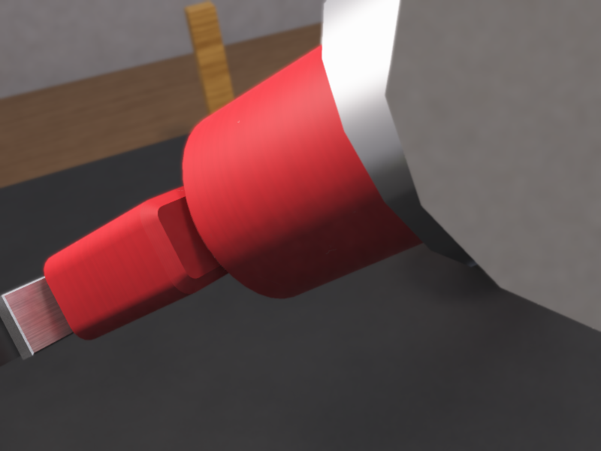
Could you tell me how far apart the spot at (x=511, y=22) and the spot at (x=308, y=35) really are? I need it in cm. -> The distance is about 283.1 cm.
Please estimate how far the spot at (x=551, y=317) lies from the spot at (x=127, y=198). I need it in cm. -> That's roughly 37.3 cm.
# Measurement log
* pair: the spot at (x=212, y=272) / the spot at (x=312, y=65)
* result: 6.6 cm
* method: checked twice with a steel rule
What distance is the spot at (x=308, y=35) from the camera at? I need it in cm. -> The camera is 292.3 cm from the spot at (x=308, y=35).
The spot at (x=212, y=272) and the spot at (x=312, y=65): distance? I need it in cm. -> I'll go with the given 6.6 cm.
